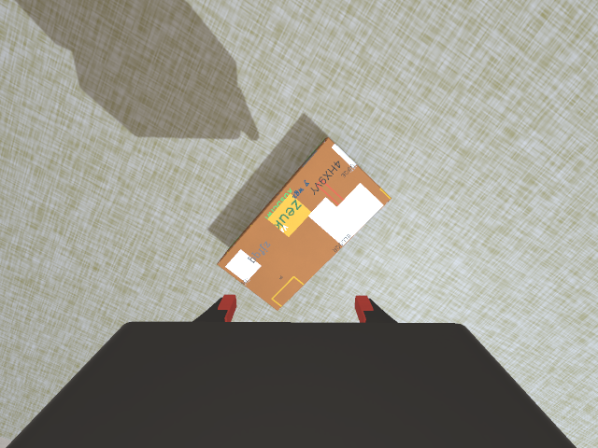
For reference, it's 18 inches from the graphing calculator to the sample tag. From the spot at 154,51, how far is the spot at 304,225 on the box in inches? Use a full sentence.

A string stretched from the spot at 304,225 on the box to the spot at 154,51 would measure 7.6 inches.

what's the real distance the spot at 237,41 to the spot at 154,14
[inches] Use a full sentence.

In the real scene, the spot at 237,41 and the spot at 154,14 are separated by 2.7 inches, point to point.

